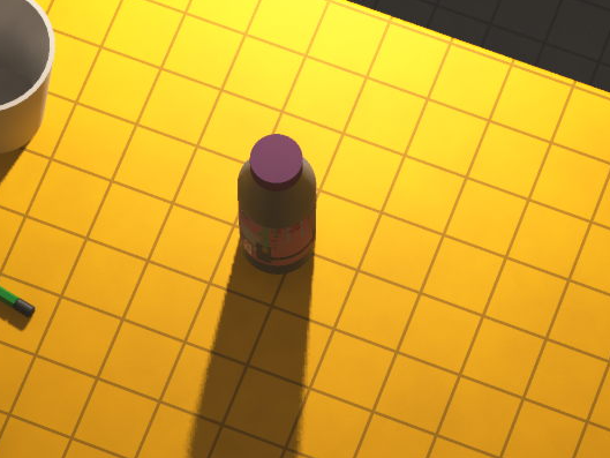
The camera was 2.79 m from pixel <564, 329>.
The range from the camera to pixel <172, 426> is 2.76 m.
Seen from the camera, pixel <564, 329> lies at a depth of 2.79 m.
